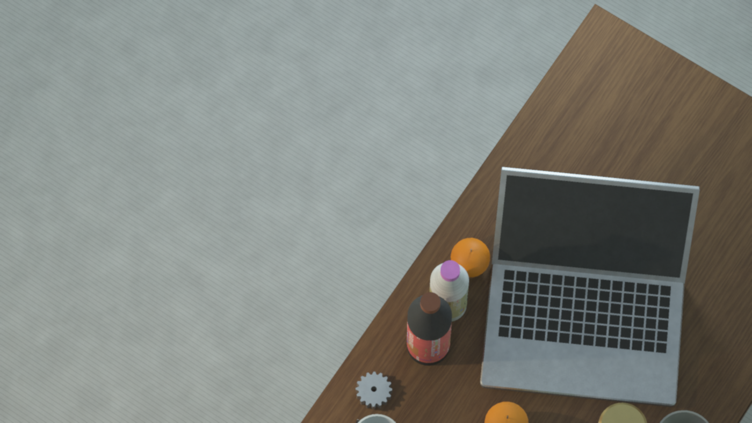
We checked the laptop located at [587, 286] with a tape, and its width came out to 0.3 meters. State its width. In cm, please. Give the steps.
True size ~ 30.0 cm (from the question)
There's nothing to calculate: the width is 30.0 cm.
